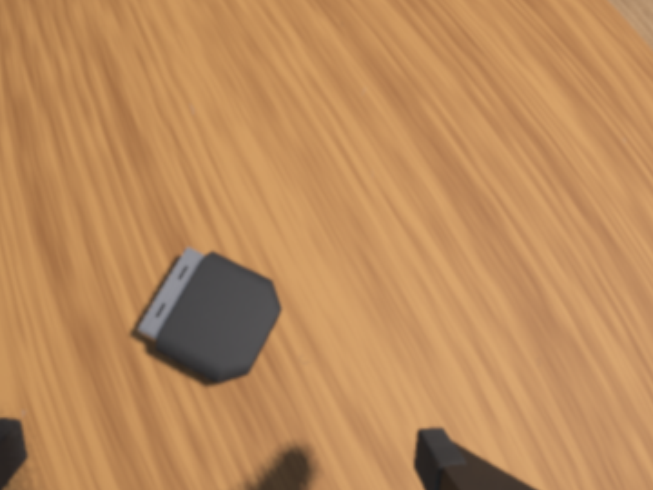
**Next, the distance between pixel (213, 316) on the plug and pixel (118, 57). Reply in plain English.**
I get 11.5 centimeters.

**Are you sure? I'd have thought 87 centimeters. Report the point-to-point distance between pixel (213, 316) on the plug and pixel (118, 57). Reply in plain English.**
About 11.5 centimeters.

